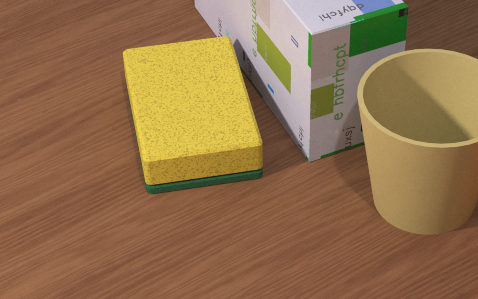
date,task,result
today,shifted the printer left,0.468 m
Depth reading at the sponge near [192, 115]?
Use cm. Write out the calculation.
Physical size ≈ 7.0 cm
Endpoints: (133, 122), (251, 105)
Size in the image = √((251 - 133)² + (122 - 105)²) = 119 px
Focal length ≈ 1240 px
Distance from the camera = focal length × physical size / size in the image = 1240 × 7.0 / 119 = 72.9 cm
